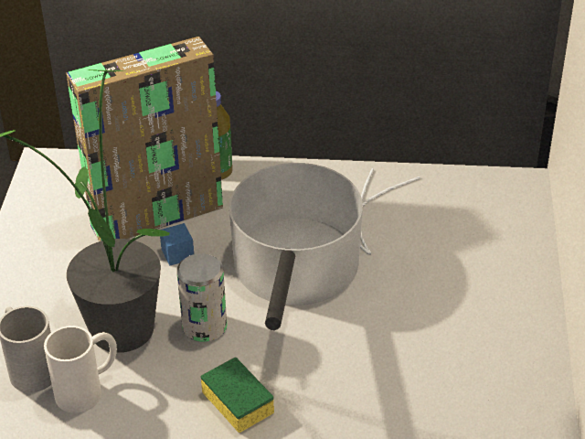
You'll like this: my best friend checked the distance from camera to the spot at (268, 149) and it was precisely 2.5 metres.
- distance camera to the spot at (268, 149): 2.5 metres.
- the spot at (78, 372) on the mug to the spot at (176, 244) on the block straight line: 0.3 metres.
